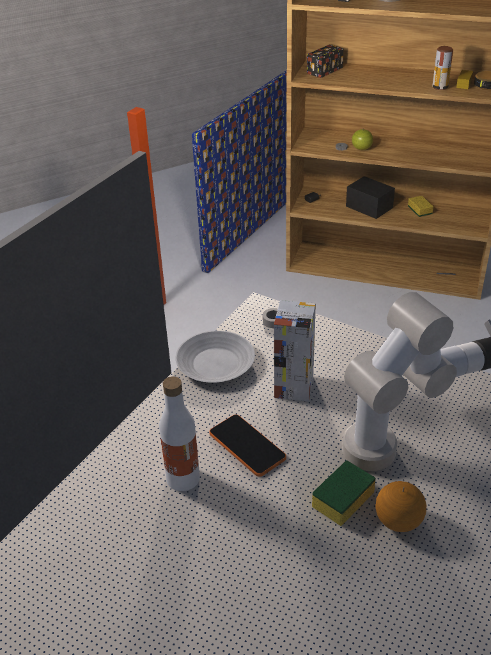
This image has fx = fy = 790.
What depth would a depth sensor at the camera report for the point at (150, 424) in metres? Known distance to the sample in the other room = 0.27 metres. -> 1.53 metres
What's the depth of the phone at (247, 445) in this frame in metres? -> 1.47 metres
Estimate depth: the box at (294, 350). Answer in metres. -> 1.49 metres
